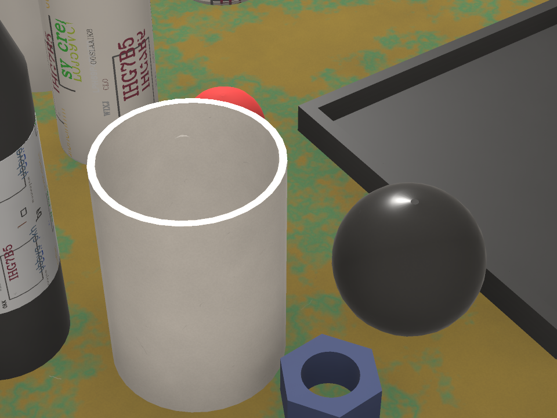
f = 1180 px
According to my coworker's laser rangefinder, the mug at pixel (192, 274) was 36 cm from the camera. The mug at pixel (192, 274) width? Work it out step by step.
Depth ≈ 36.0 cm (your figure)
Opposite edges: (98, 255), (286, 255)
Apparent size = 286 − 98 = 188 px
True size = depth × apparent size / focal length = 36.0 × 188 / 1180 = 5.7 cm
